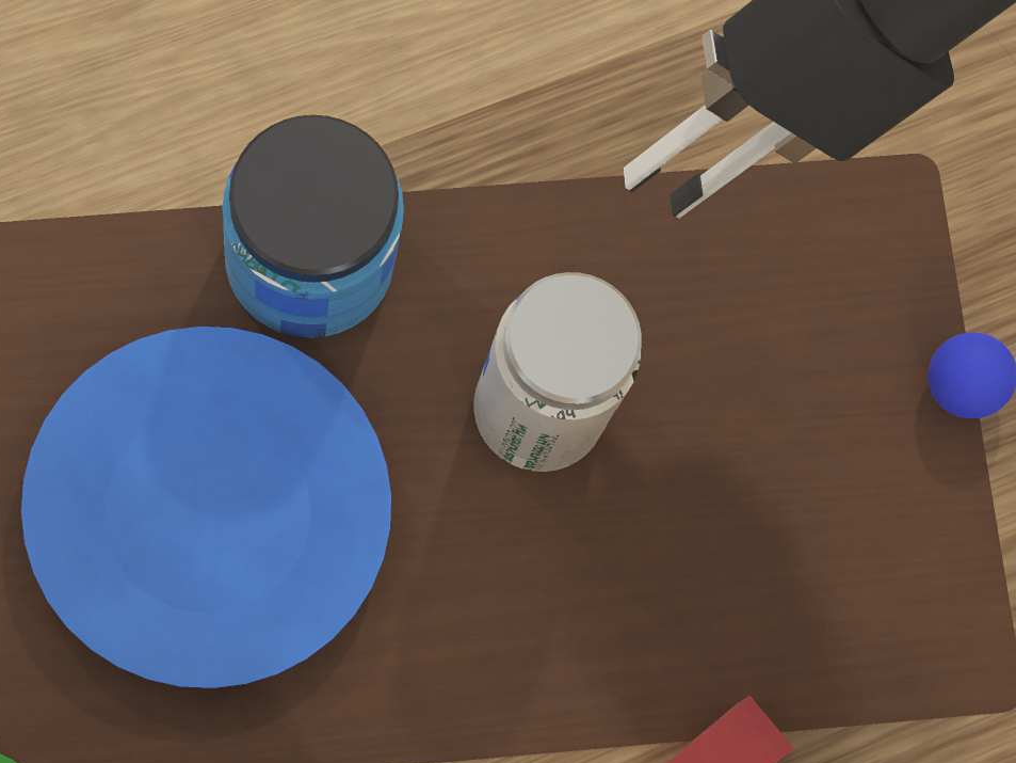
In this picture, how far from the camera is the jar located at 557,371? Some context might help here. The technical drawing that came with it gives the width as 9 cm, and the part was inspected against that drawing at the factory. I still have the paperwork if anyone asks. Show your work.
Physical size ≈ 9.0 cm, as given
Endpoints: (491, 346), (623, 398)
Apparent size = √((623 - 491)² + (398 - 346)²) = 142 px
Focal length ≈ 2220 px
Distance = focal length · physical size / apparent size = 2220 · 9.0 / 142 = 140.7 cm
